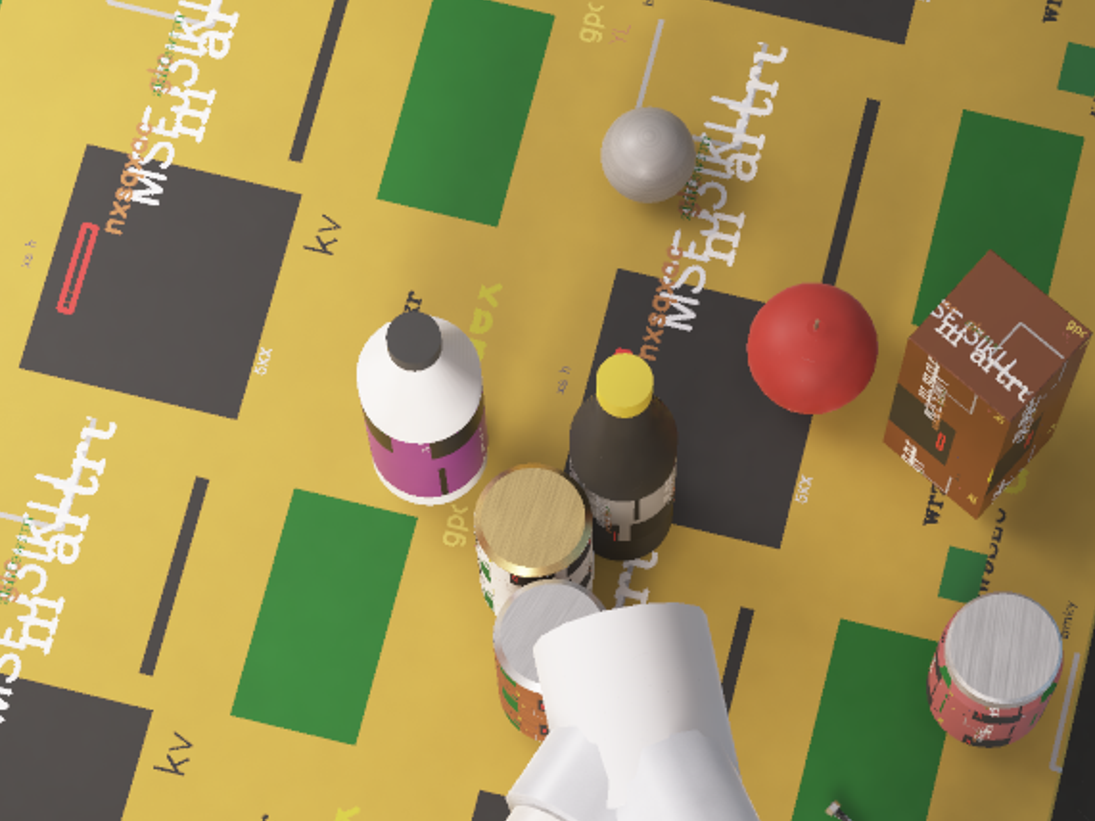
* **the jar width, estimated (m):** 0.07
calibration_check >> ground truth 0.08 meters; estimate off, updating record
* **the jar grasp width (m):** 0.08
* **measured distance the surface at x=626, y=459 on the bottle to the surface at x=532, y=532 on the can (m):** 0.08
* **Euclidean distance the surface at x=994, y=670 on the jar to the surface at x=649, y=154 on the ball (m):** 0.45
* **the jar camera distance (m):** 2.28
